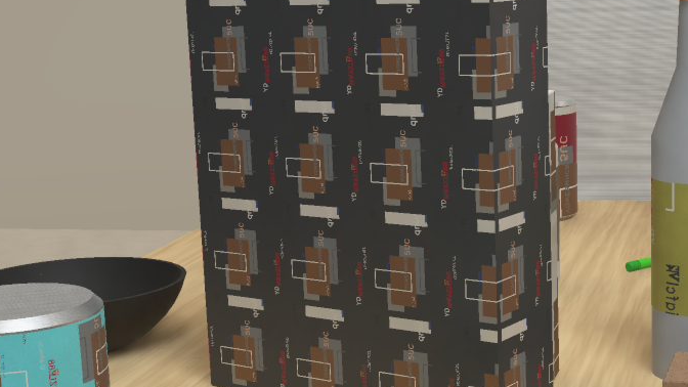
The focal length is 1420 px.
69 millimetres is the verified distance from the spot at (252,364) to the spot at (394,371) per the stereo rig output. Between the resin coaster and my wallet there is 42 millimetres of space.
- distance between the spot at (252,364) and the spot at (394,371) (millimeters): 69
